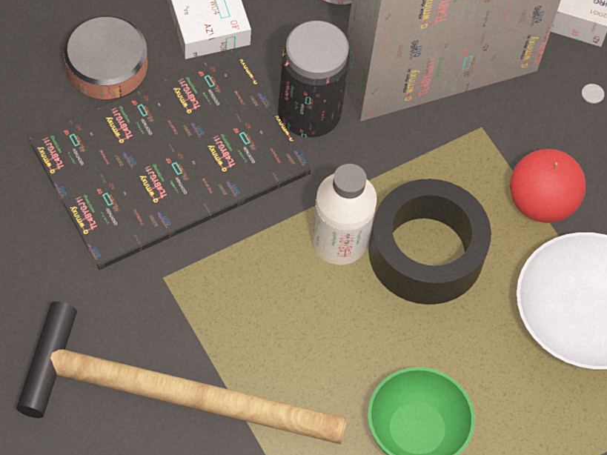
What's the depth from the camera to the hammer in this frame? It's roughly 1.54 m from the lens.
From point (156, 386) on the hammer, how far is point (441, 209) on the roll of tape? roughly 0.33 m
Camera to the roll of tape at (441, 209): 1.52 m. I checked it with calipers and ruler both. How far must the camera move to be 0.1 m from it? That would be 1.42 m.
